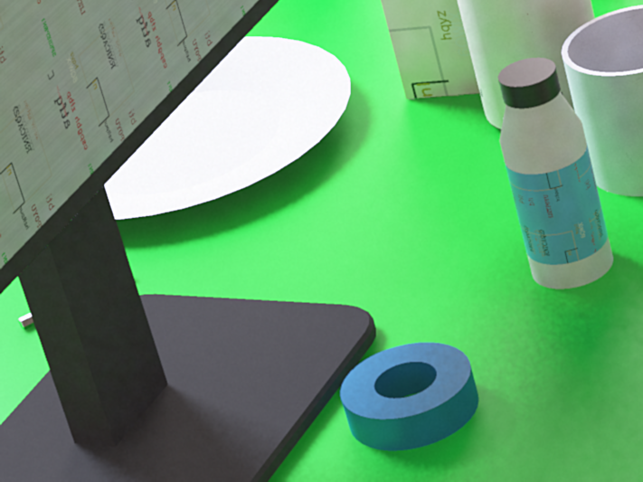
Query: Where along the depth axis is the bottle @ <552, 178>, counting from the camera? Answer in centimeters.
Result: 153 centimetres.
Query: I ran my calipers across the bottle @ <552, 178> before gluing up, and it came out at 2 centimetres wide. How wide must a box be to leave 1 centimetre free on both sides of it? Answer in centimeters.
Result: 4 centimetres.
